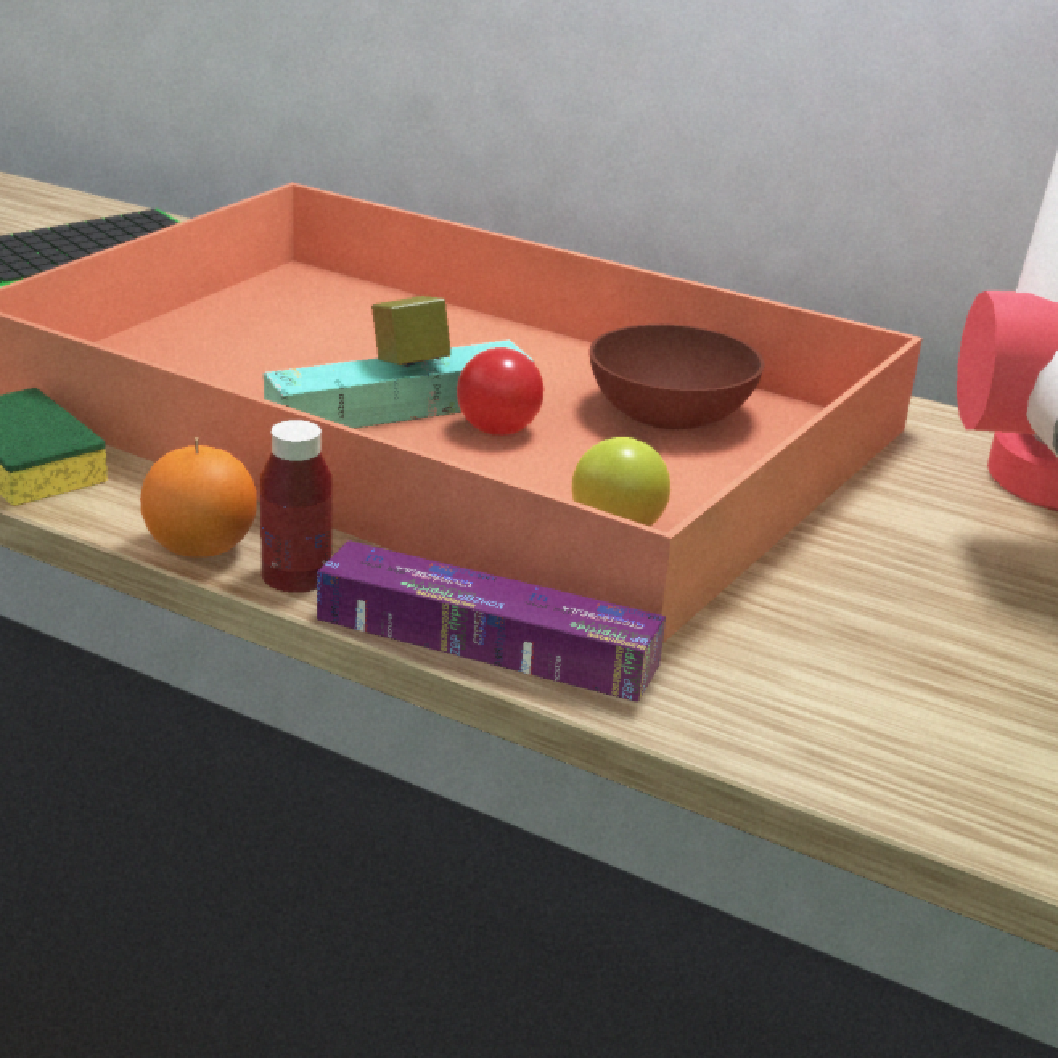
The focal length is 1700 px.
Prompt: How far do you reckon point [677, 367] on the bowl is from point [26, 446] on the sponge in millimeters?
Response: 515

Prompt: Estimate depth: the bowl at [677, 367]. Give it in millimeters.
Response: 1343

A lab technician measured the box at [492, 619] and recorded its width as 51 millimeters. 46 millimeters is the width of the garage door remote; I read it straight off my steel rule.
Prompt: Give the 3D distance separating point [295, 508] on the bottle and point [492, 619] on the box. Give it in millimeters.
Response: 146

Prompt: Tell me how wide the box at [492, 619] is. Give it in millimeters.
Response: 51

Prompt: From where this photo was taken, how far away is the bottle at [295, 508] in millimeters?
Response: 1038

